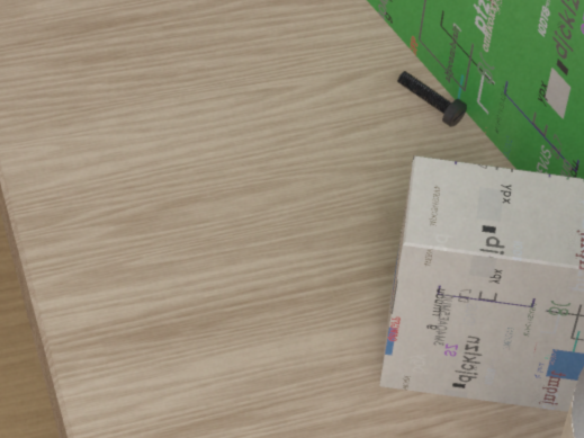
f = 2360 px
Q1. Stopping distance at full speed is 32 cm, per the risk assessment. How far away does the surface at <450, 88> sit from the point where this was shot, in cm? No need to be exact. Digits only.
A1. 95

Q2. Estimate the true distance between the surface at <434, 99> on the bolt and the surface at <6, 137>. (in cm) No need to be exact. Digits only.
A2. 17

